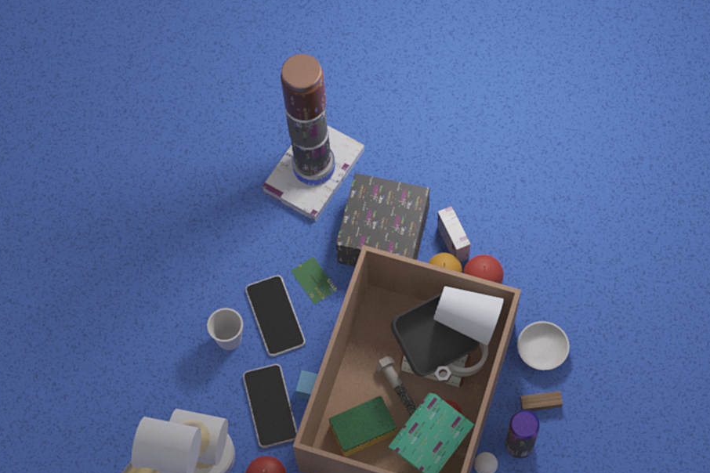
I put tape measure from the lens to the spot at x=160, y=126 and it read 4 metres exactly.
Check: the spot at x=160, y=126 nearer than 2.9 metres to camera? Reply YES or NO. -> NO
